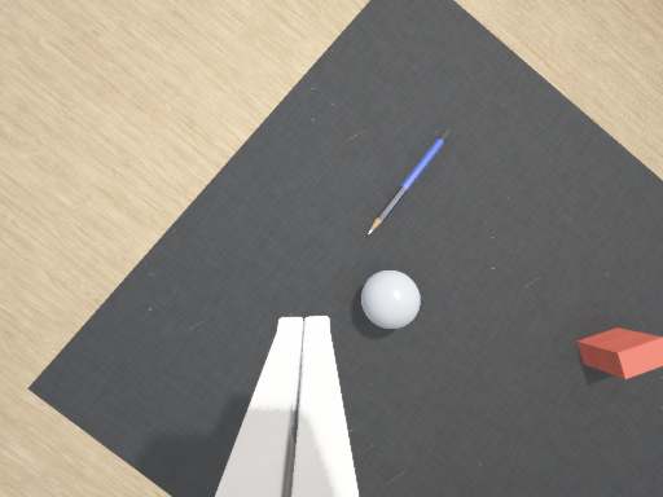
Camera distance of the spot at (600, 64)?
~126.7 centimetres.
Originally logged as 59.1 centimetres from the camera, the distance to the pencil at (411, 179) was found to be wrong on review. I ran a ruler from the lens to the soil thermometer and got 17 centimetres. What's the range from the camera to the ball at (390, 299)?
~24.5 centimetres.
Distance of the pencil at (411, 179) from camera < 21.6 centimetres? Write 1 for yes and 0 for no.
0
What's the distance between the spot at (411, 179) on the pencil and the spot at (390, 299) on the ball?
~13.8 centimetres.
